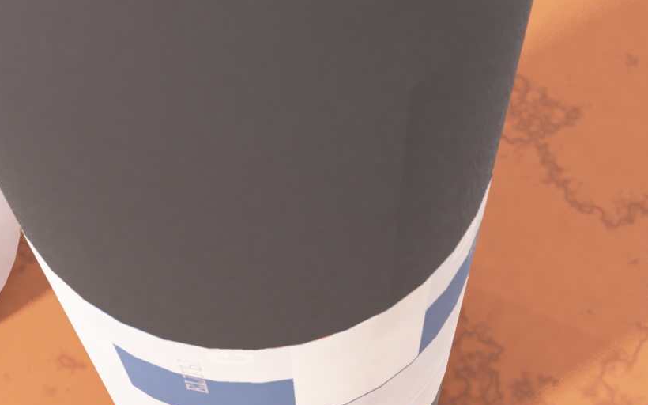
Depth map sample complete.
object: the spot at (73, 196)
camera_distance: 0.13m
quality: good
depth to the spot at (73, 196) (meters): 0.13
